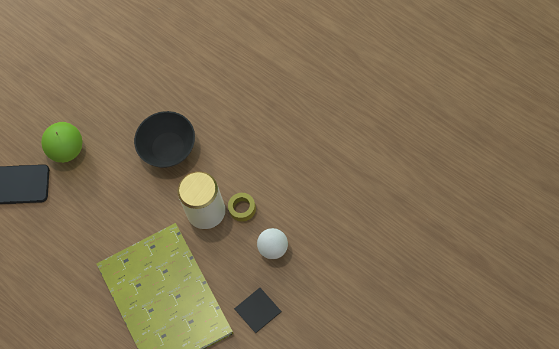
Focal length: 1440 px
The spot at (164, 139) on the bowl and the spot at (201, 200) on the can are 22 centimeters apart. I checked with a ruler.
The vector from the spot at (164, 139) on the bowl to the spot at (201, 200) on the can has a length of 22 centimeters.
